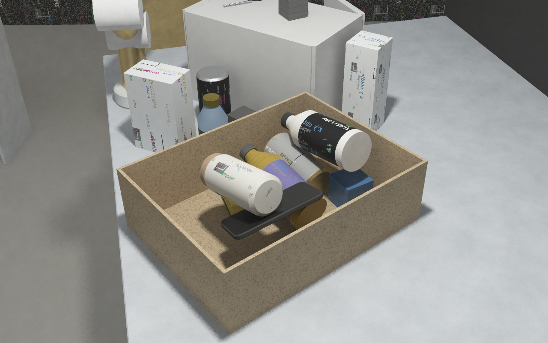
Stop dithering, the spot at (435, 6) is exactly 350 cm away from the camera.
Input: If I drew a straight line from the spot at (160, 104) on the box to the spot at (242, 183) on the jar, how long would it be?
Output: about 29.1 cm
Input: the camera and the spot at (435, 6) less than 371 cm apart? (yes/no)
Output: yes
